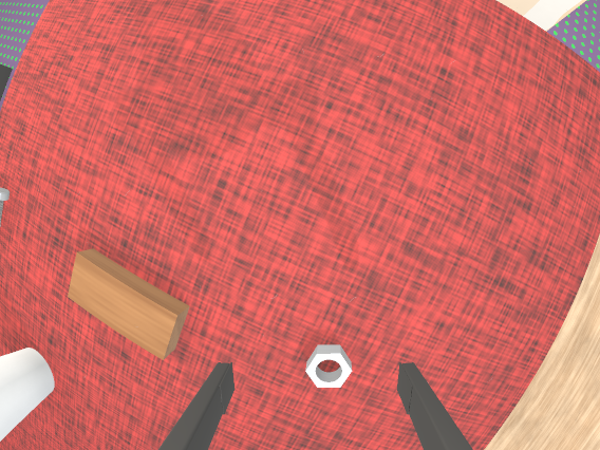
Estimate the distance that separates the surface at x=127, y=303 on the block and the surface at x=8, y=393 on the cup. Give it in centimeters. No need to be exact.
15
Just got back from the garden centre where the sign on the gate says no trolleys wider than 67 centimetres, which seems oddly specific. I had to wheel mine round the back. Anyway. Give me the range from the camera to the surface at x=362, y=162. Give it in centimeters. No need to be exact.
20
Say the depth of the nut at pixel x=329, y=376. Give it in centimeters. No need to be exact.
21
